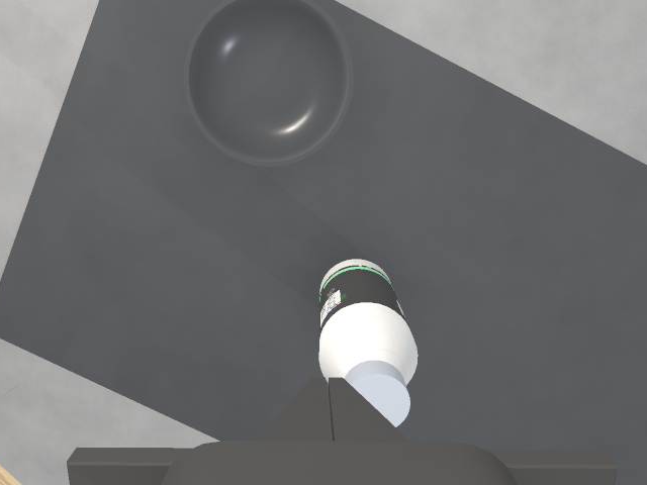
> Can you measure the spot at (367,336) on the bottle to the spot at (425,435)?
Looks like 0.19 metres.
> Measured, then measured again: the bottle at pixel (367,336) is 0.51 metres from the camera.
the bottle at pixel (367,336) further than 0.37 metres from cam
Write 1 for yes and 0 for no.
1
